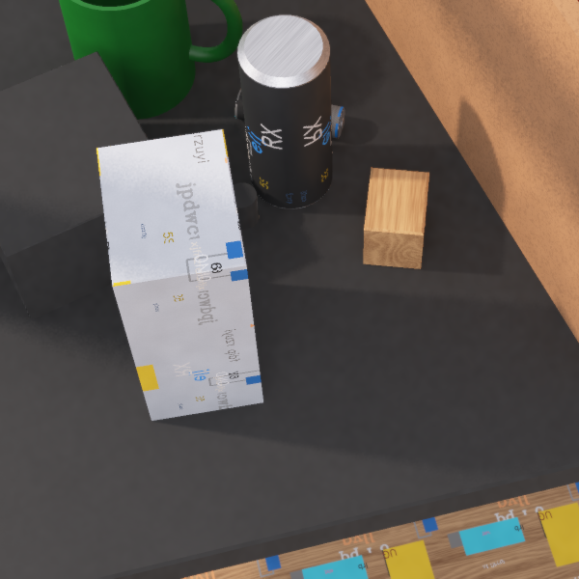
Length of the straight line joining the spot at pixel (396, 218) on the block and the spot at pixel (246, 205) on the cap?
9.6 cm
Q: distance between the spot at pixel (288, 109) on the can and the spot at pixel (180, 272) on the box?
~15.6 cm
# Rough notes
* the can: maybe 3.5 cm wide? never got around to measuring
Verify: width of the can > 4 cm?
yes
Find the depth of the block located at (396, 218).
Roughly 86.8 cm from the viewpoint.
